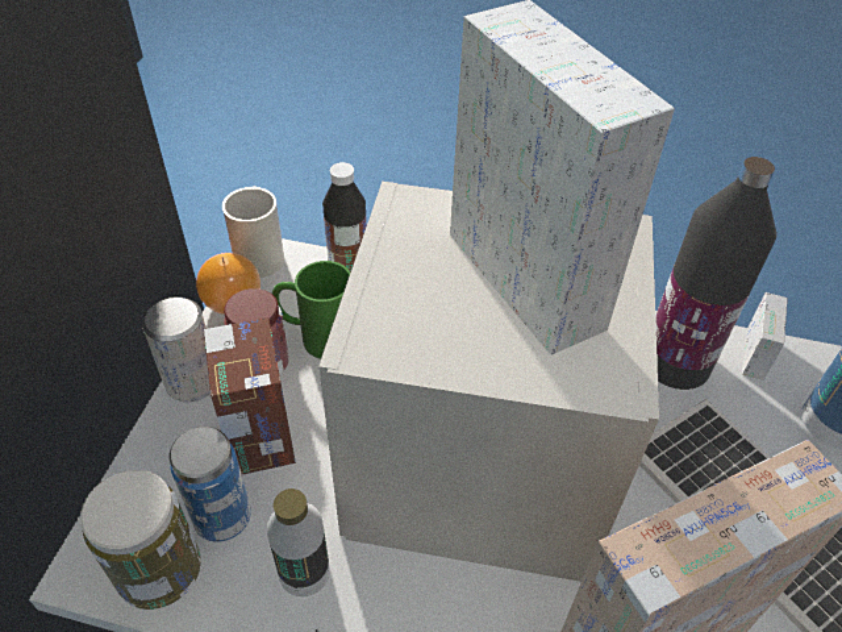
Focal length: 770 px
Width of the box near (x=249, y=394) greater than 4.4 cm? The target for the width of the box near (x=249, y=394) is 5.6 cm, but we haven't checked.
Yes.

